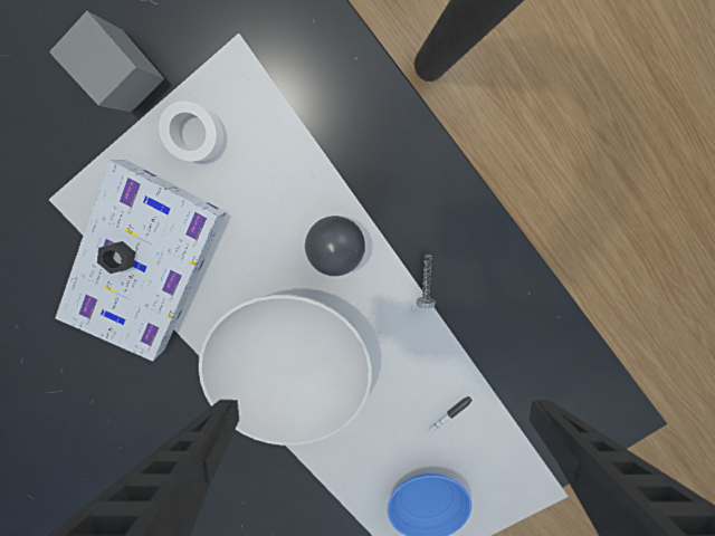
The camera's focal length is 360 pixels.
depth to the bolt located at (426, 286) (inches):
15
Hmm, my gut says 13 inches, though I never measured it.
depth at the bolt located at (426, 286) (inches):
15
